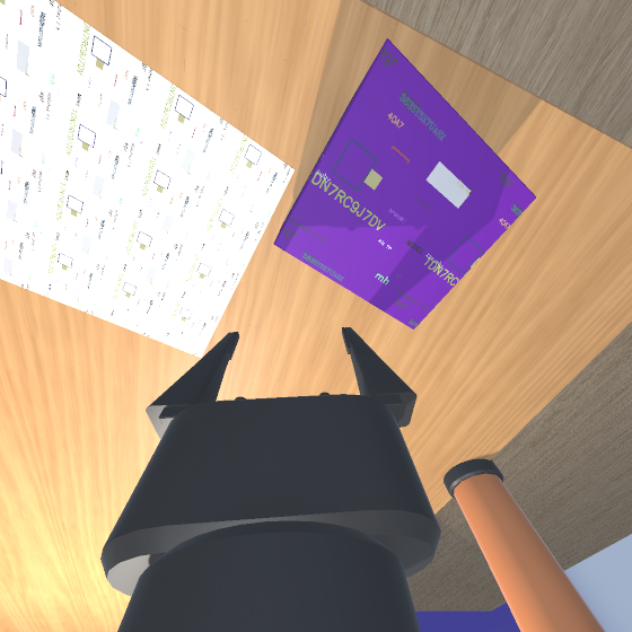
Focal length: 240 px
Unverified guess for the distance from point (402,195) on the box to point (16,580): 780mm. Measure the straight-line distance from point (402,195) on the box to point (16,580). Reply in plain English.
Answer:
About 952mm.
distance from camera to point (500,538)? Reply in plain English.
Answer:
Roughly 315mm.
